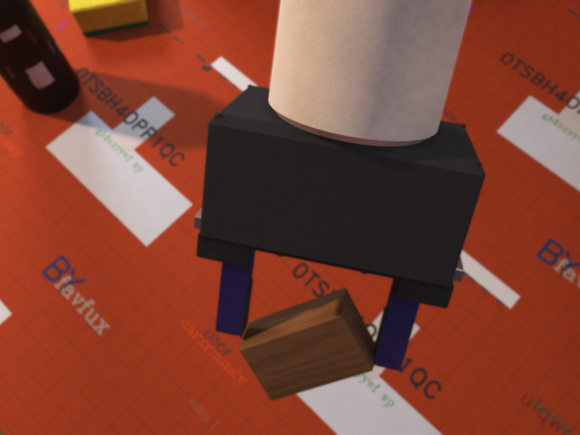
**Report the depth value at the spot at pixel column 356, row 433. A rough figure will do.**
18 in

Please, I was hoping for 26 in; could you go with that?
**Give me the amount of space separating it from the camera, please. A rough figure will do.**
18 in

